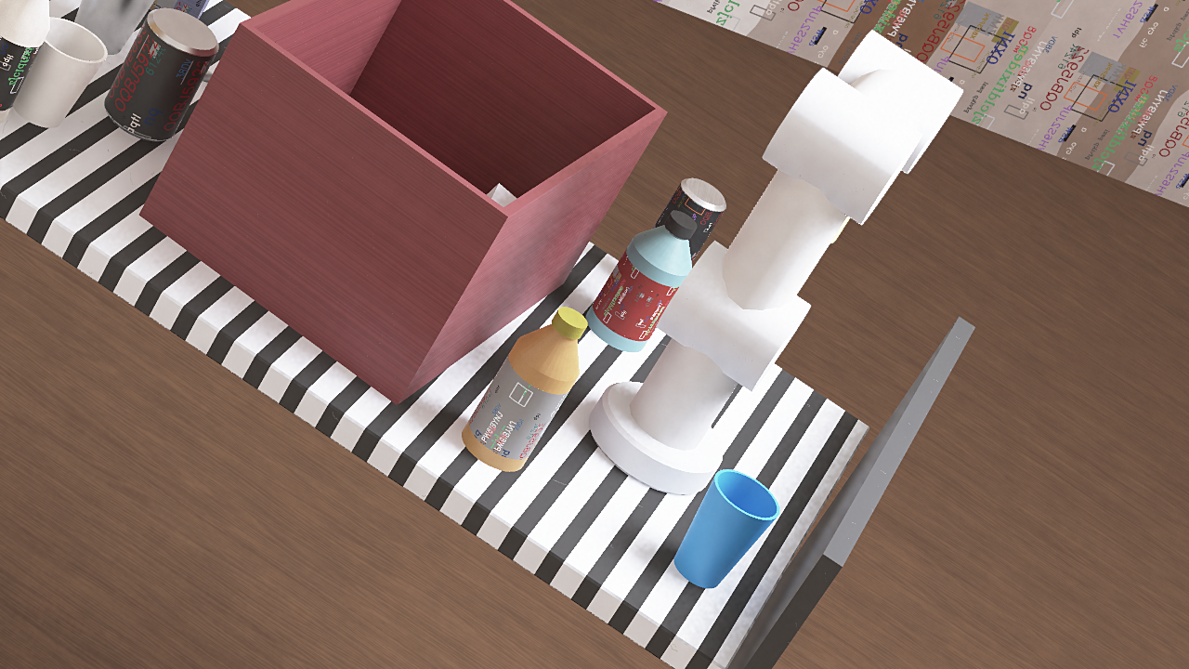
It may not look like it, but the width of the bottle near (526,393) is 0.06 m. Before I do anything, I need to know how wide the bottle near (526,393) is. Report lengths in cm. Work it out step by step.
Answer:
Actual span ≈ 6.0 cm (from the question)
No estimate is needed, so the answer is 6.0 cm.
